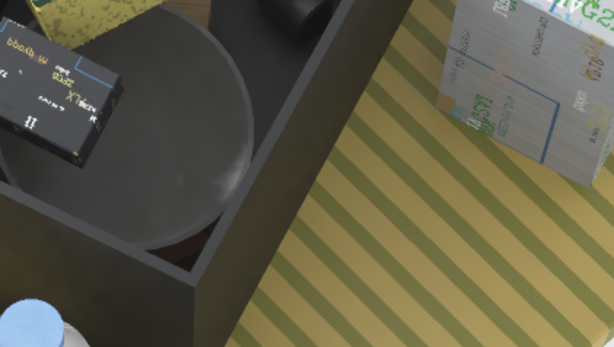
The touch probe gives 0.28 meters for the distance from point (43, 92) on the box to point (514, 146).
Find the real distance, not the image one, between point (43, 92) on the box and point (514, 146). 0.28 meters
